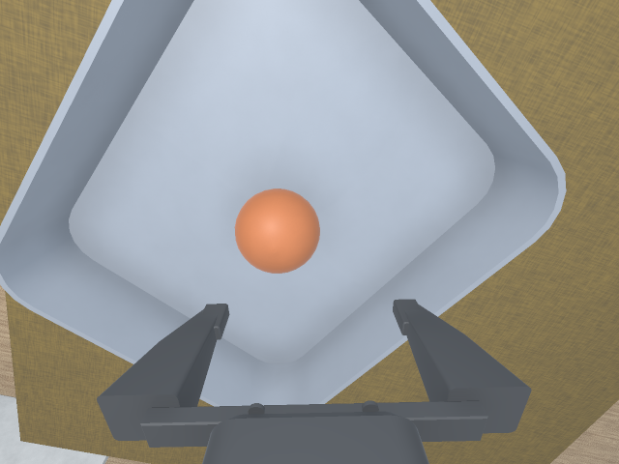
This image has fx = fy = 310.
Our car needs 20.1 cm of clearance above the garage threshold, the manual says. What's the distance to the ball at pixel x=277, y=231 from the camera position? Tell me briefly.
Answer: Looks like 20.9 cm.
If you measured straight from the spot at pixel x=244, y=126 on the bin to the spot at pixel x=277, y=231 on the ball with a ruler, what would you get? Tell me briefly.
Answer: It comes to 9.4 cm.
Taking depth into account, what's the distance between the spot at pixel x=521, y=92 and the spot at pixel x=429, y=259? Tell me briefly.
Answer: Close to 14.8 cm.
